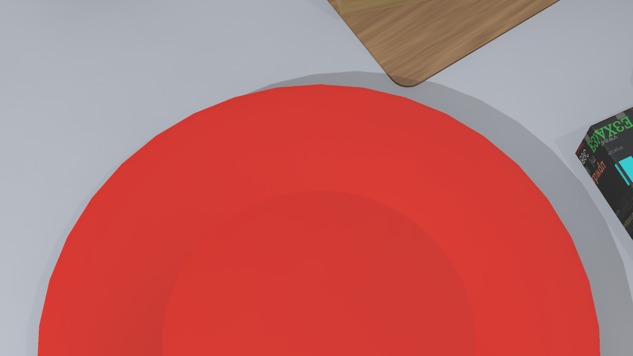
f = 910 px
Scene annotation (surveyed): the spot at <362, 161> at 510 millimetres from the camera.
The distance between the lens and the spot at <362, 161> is 510 millimetres.
